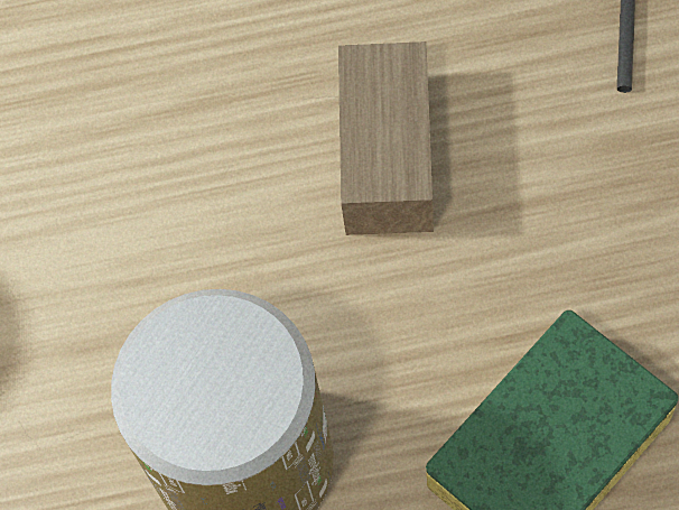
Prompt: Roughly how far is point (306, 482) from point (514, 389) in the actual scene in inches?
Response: 3.7

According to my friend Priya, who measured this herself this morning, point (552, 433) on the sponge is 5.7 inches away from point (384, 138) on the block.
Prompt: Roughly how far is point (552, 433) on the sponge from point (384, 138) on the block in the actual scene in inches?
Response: 5.7

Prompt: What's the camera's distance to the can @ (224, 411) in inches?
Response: 24.6

